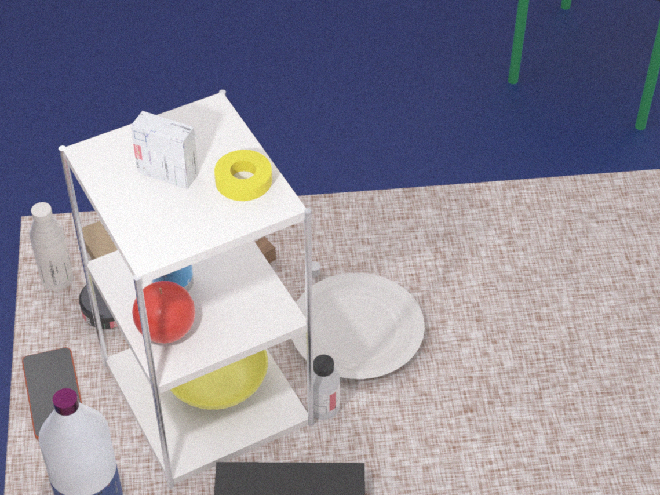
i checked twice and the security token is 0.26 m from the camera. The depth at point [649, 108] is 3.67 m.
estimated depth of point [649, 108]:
3.67 m
